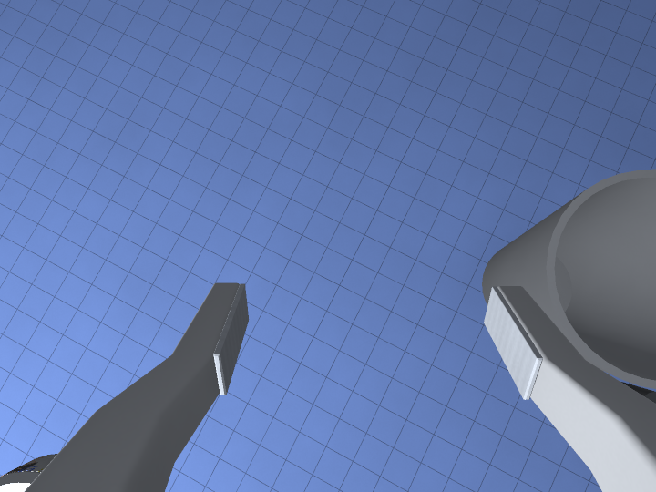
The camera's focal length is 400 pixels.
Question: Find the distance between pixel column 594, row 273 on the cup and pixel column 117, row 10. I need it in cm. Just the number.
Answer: 36.6

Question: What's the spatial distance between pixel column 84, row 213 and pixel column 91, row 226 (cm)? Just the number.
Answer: 1.1

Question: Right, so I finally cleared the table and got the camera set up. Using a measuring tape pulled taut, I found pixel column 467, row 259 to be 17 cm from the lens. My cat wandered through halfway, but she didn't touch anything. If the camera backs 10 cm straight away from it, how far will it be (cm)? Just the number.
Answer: 27

